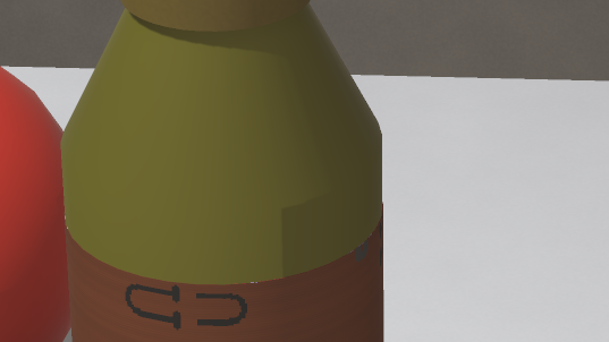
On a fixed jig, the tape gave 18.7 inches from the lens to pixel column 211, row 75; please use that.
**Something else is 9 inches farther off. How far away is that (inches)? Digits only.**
27.7

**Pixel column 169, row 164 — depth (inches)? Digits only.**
18.7

